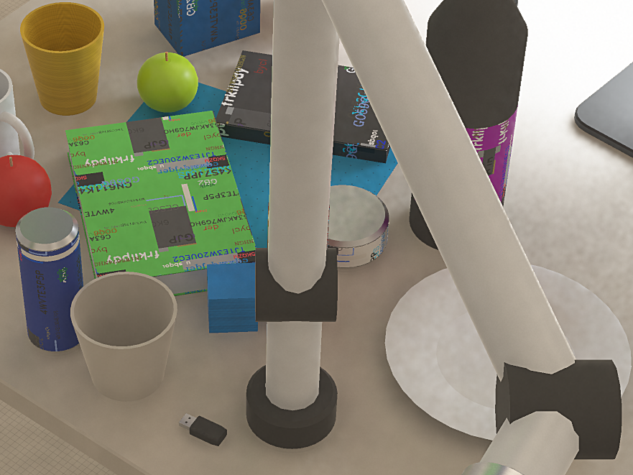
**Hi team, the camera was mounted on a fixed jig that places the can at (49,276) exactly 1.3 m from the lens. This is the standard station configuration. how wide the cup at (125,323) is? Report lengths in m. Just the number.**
0.08

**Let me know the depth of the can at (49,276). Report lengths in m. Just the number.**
1.3

